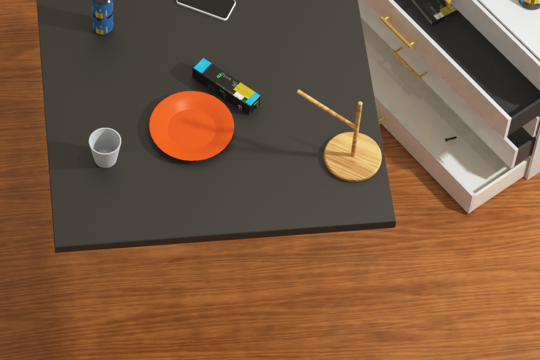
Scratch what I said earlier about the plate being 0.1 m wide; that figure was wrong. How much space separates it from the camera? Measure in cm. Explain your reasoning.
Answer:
Actual size ≈ 21.2 cm
Endpoints: (149, 125), (233, 125)
Size in the image = 233 - 149 = 84 px
Focal length ≈ 2200 px
Depth = focal length * actual size / size in the image = 2200 * 21.2 / 84 = 555.2 cm
